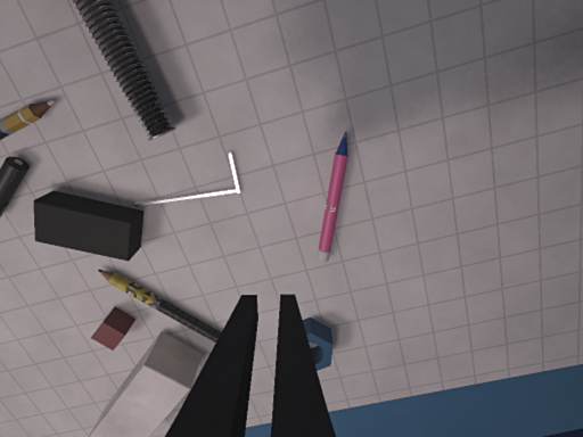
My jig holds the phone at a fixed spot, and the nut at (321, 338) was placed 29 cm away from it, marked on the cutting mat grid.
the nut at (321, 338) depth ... 29 cm
